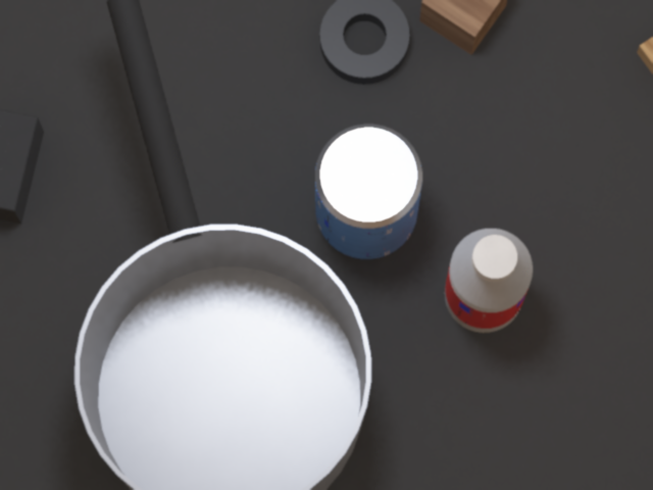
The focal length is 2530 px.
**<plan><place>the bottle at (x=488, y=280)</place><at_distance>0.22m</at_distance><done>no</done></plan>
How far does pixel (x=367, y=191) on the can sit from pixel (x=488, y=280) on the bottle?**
0.1m

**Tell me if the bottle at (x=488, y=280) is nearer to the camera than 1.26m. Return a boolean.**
false

